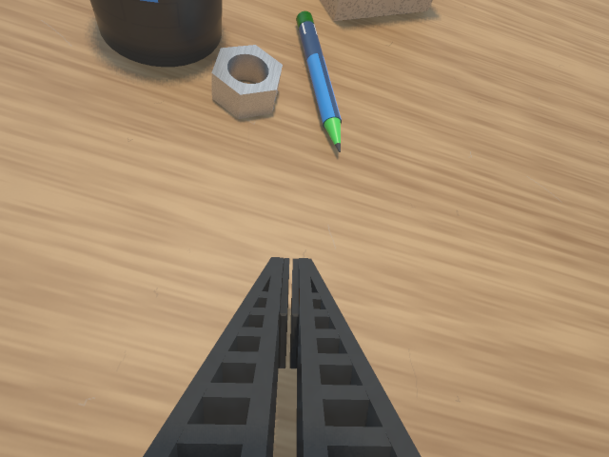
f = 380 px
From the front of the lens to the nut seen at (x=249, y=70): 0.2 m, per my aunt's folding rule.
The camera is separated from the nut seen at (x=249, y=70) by 0.2 m.
